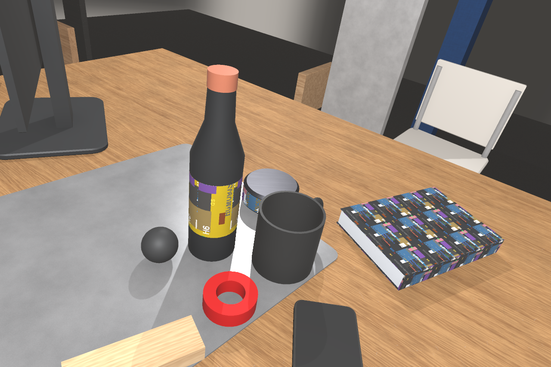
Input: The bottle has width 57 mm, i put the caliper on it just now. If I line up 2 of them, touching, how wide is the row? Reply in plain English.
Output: That comes to 114 mm.
